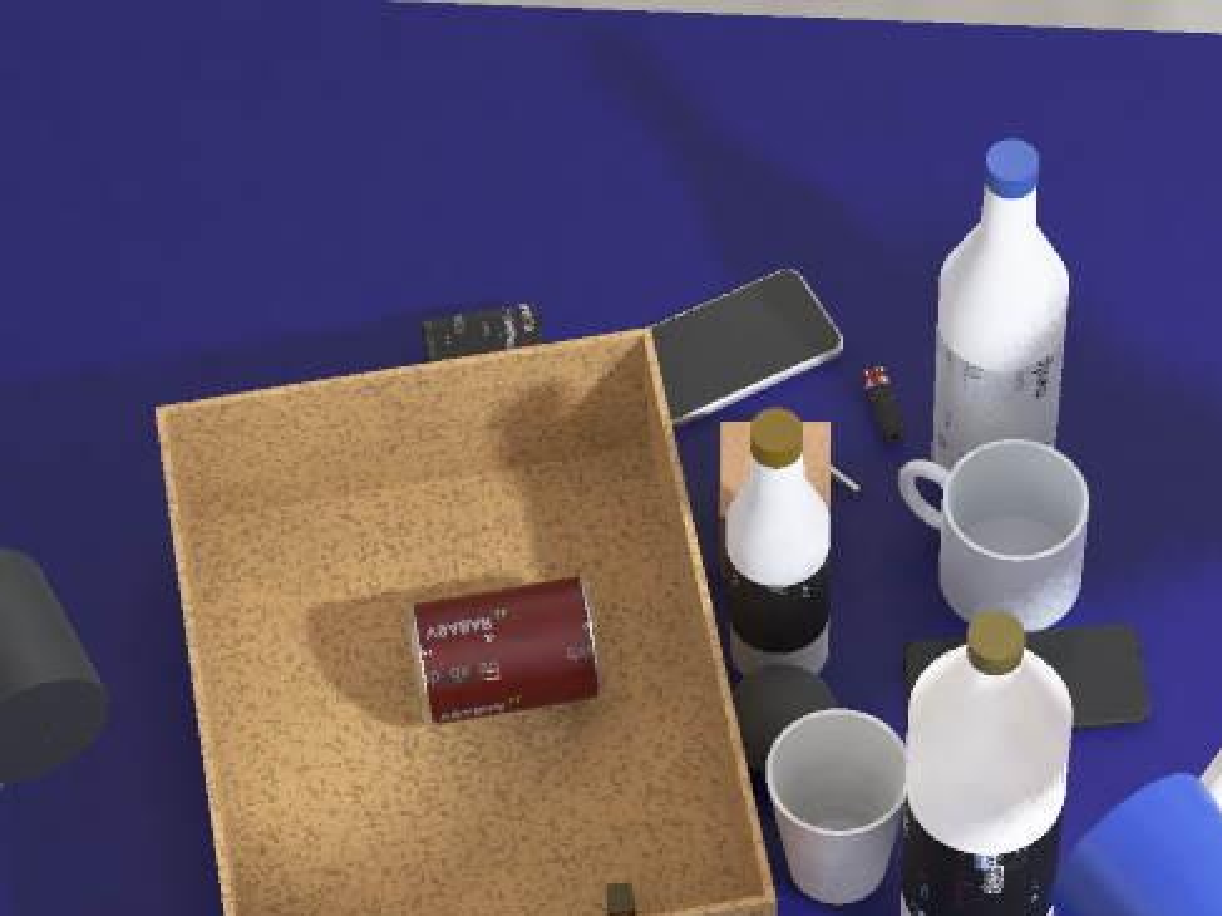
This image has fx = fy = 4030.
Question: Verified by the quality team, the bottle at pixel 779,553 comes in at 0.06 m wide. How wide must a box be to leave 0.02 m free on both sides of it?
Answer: It works out to 0.1 m.

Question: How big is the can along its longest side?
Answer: It's 0.11 m long.

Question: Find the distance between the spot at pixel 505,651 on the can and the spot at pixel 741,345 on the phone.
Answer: I get 0.32 m.

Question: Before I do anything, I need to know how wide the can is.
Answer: 0.07 m wide.

